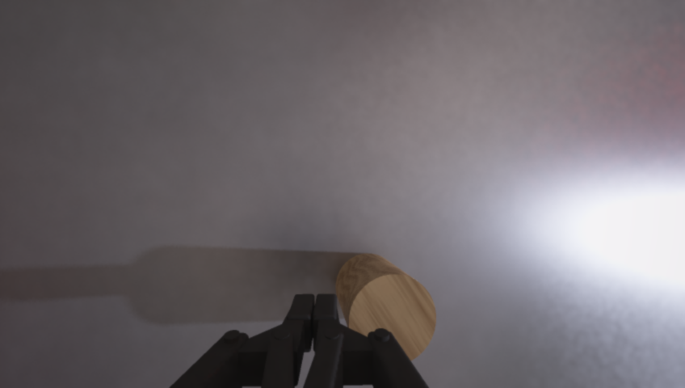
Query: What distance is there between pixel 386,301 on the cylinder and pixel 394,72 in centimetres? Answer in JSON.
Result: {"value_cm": 12.9}
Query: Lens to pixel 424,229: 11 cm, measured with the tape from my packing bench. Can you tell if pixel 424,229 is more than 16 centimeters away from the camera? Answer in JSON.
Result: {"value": false}
